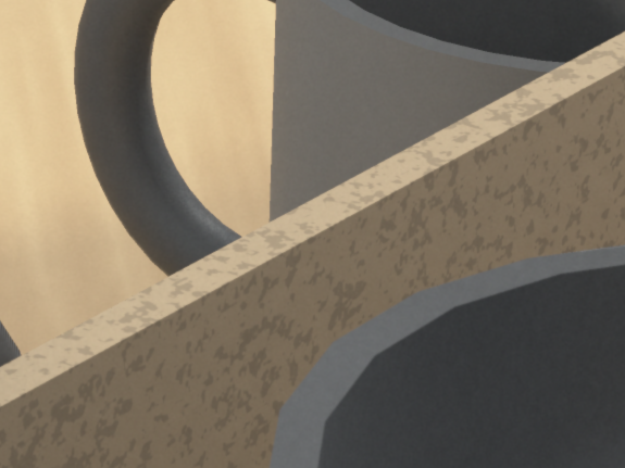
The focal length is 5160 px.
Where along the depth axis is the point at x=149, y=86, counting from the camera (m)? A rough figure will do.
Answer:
0.67 m
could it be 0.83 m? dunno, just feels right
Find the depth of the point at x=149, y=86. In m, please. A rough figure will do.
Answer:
0.67 m
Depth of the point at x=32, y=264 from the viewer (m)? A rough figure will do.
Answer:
0.71 m
